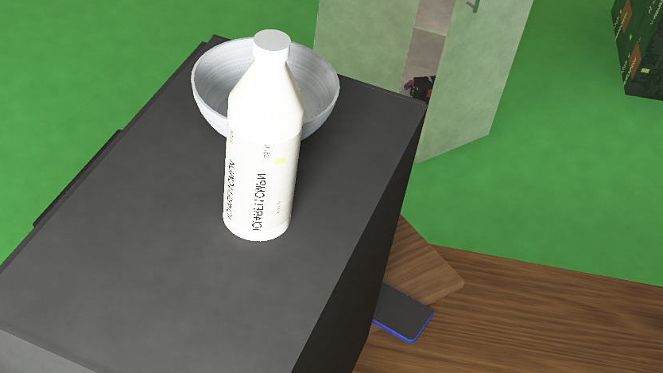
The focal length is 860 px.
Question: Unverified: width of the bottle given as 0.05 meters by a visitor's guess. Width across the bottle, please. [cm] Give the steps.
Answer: Distance from the camera ~ 73.2 cm
Opposite edges: (226, 133), (300, 137)
Size in the image = sqrt((300 - 226)**2 + (137 - 133)**2) = 74 px
True size = distance from the camera * size in the image / focal length = 73.2 * 74 / 860 = 6.3 cm
